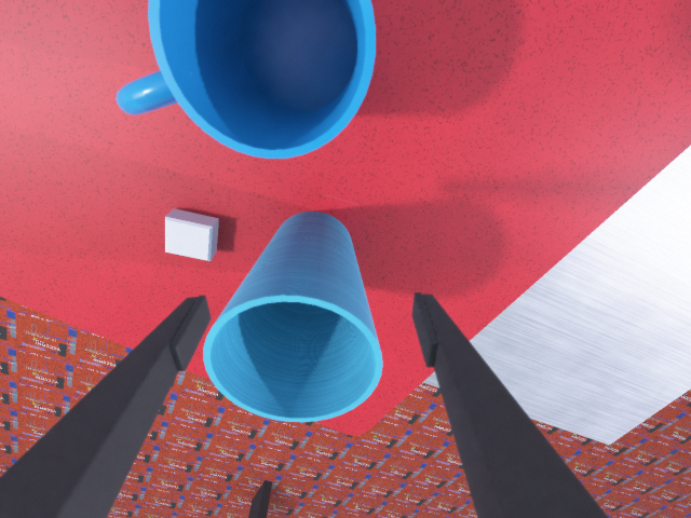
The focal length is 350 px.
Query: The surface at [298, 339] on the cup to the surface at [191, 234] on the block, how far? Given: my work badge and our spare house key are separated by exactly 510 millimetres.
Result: It comes to 94 millimetres.
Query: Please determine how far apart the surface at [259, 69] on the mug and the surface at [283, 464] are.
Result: Roughly 2249 millimetres in a straight line.
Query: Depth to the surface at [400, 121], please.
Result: The depth is 200 millimetres.
